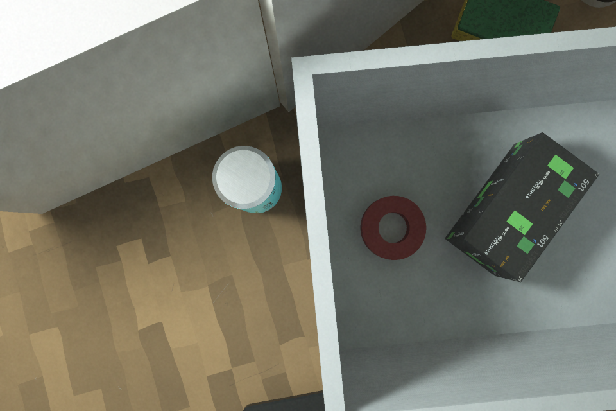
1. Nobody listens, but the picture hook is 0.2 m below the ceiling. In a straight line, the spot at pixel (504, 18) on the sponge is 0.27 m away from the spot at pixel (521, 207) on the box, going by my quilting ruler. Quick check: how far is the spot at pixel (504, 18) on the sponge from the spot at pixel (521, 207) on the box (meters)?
0.27
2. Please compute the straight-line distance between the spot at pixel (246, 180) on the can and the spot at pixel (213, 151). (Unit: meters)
0.202
